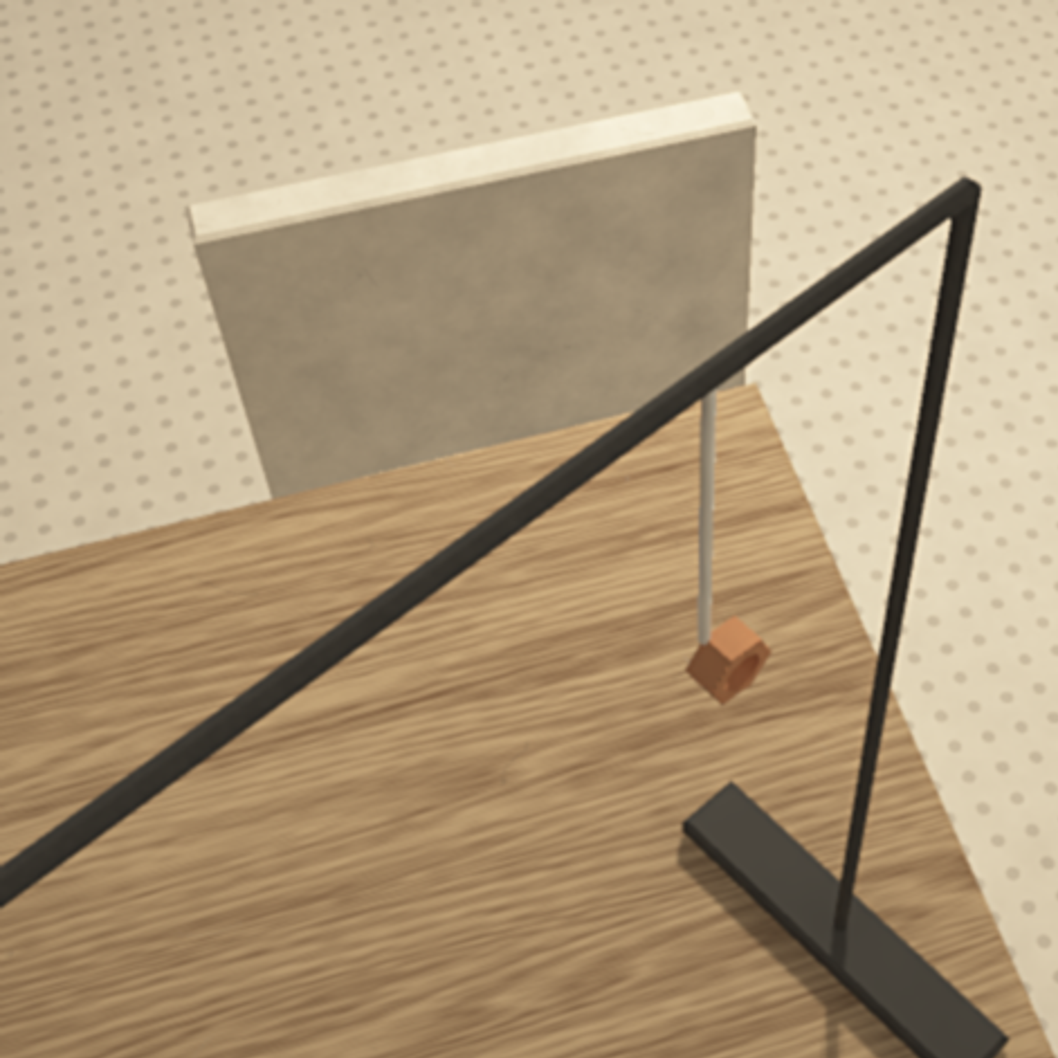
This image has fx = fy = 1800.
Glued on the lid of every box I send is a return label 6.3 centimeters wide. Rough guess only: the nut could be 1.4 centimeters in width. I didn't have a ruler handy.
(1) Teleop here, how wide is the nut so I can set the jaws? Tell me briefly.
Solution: Approximately 1.9 centimeters.
